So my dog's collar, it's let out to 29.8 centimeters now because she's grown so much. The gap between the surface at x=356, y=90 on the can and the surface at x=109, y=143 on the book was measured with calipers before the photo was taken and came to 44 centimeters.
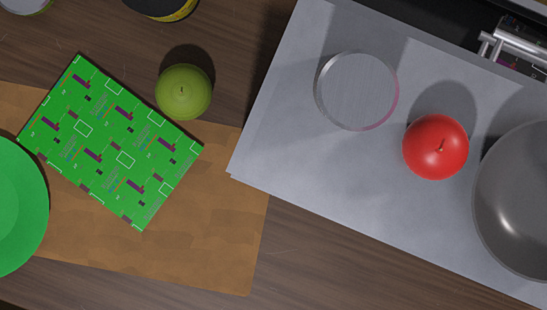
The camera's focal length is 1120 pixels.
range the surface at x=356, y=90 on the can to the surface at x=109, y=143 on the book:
44 centimeters.
